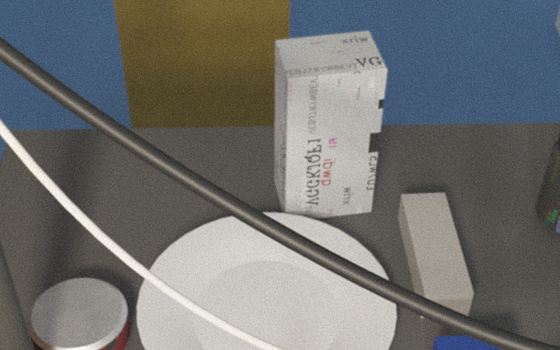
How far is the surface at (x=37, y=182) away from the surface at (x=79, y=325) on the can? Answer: 23.4 centimeters
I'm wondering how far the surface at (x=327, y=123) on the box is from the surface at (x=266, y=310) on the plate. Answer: 17.8 centimeters
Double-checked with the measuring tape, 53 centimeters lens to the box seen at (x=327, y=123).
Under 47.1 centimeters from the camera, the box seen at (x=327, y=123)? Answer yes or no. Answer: no
